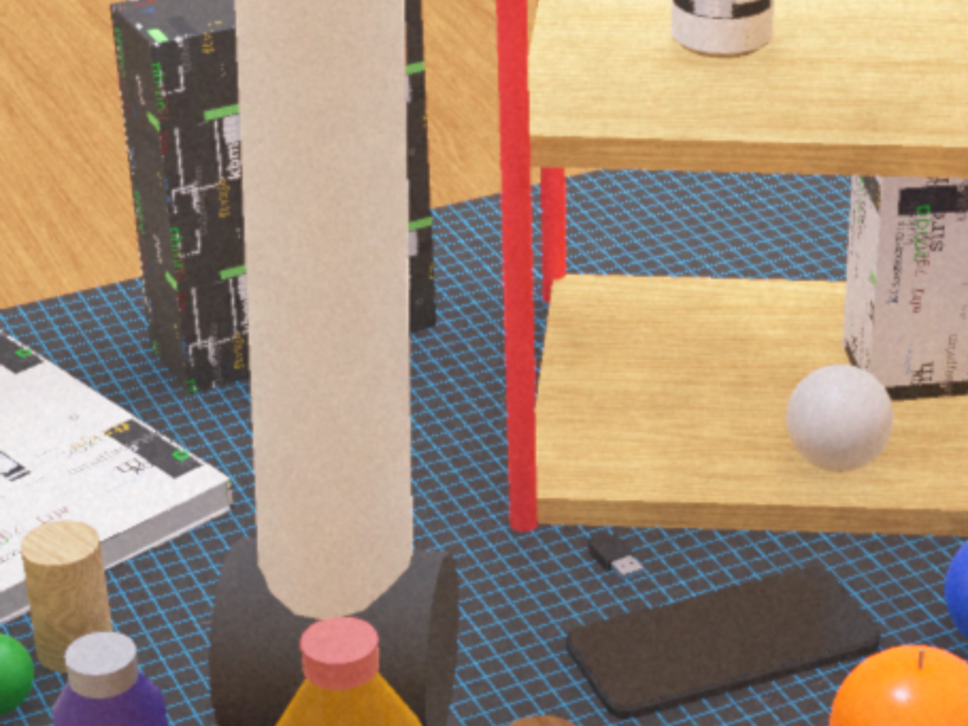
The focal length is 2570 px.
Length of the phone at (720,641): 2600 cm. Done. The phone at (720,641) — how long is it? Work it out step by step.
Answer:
2600 cm can't be right, so I'll go by the picture.
Distance from the camera ≈ 128.0 cm
Edges: (585, 678), (856, 606)
Size in pixels = √((856 − 585)² + (678 − 606)²) = 280 px
Physical size = distance from the camera × size in pixels / focal length = 128.0 × 280 / 2570 = 13.9 cm
